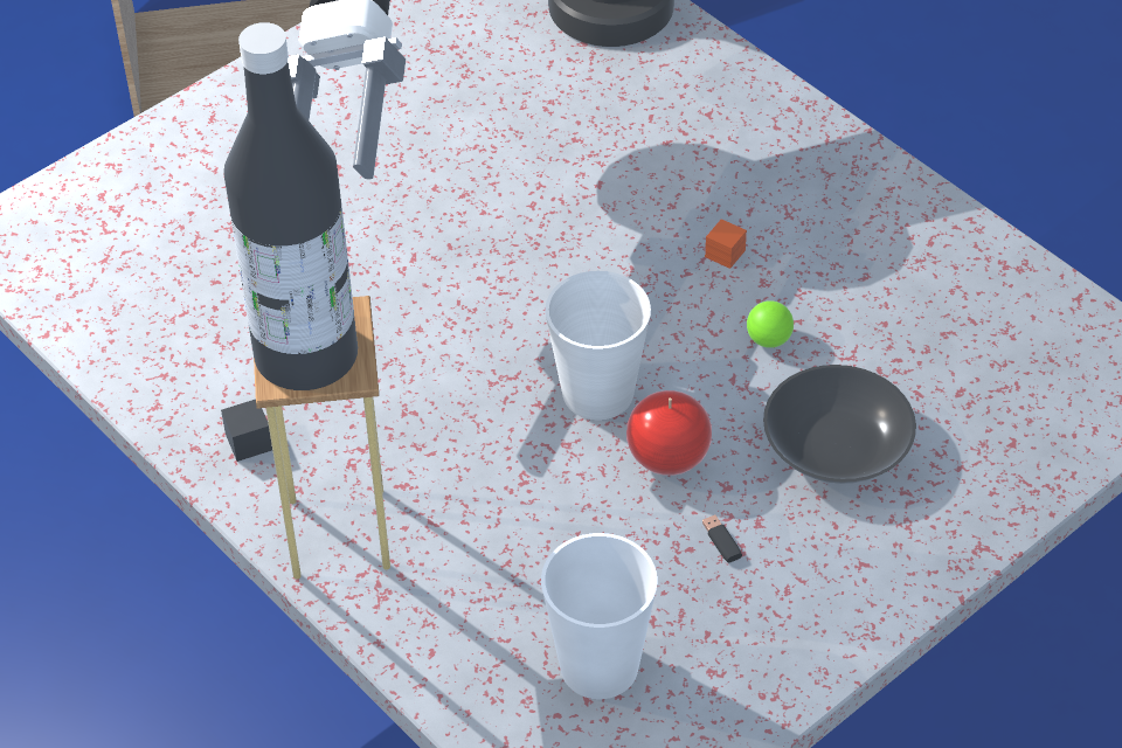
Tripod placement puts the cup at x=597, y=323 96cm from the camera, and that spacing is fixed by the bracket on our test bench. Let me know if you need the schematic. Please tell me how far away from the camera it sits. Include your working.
Depth = 96.0 cm, as given
Answer: 96.0 cm
